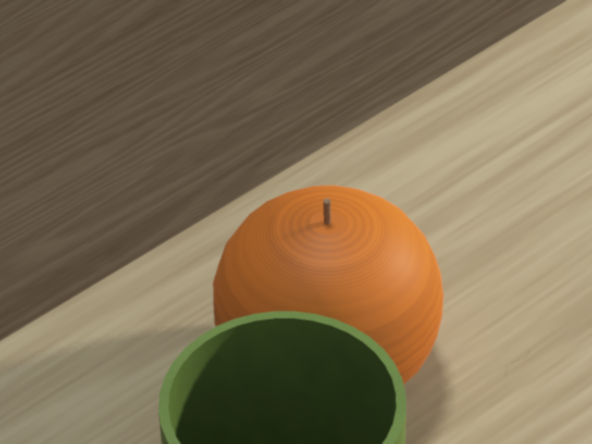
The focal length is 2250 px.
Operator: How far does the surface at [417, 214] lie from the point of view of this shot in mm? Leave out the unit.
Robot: 881
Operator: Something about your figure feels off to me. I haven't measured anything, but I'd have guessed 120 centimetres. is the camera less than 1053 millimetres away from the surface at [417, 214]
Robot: yes
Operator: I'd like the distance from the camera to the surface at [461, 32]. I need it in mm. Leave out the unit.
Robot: 2172
